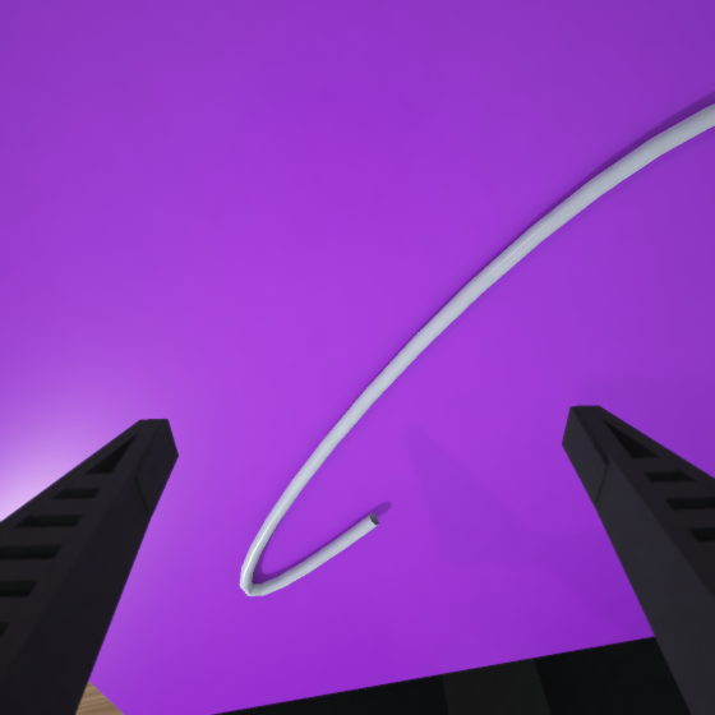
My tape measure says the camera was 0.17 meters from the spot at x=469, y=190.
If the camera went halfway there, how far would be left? Going by the figure you gave, it's 0.085 meters.
